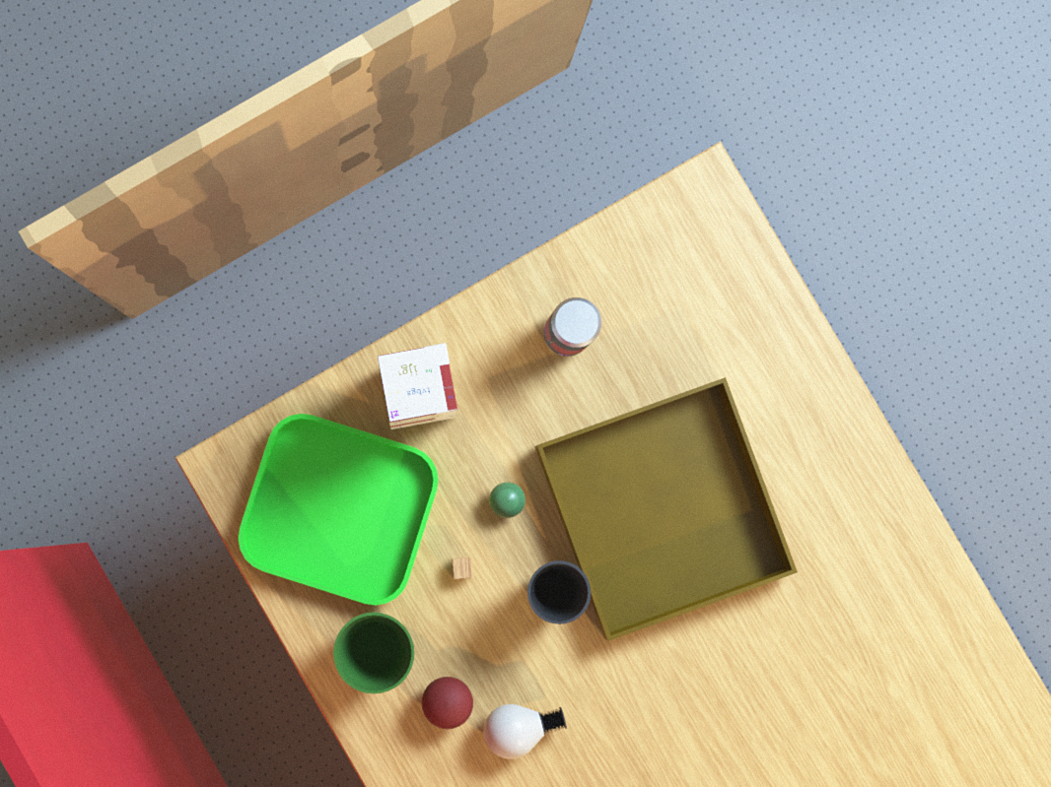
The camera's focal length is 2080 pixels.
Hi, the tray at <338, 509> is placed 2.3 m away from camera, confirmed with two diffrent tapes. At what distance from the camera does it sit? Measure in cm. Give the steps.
Distance ≈ 230.0 cm (from the question)
There's nothing to calculate: the depth is 230.0 cm.
